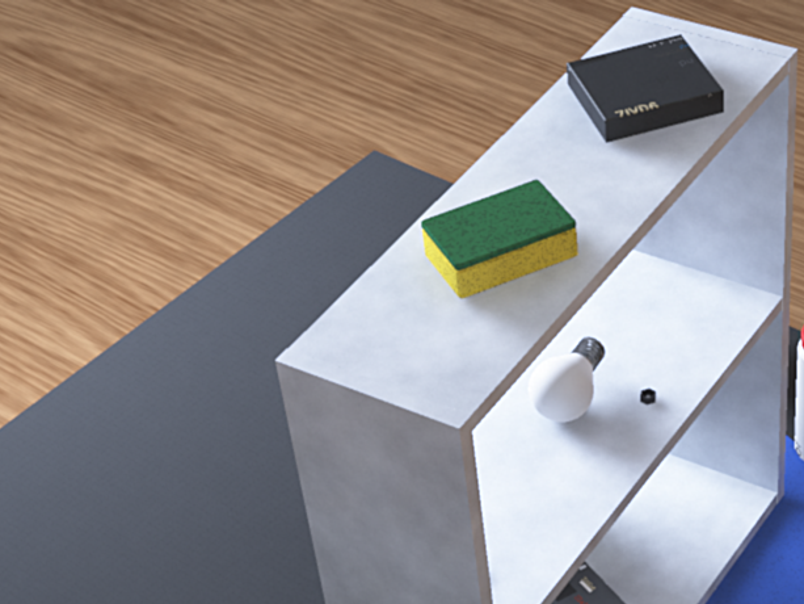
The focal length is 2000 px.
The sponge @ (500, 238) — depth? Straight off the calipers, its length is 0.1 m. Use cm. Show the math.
Actual size = 10.0 cm (your figure)
Endpoints: (432, 263), (567, 212)
Apparent size = √((567 - 432)² + (263 - 212)²) = 144 px
Depth = focal length × actual size / apparent size = 2000 × 10.0 / 144 = 138.9 cm
